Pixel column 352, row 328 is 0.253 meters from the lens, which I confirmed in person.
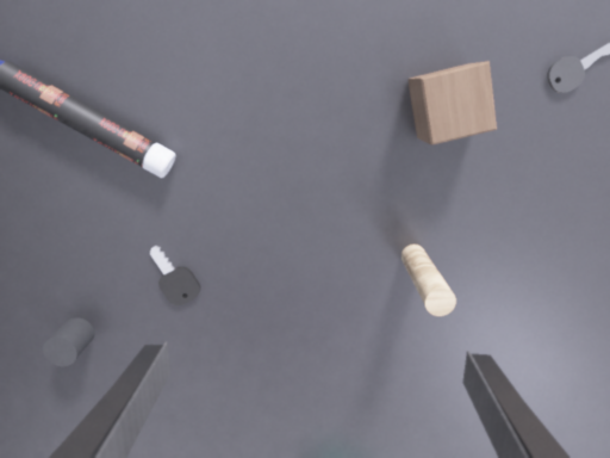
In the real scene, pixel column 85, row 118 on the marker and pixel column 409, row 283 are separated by 0.179 meters, point to point.
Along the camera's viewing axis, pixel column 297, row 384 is 0.265 meters out.
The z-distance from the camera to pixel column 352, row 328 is 0.253 meters.
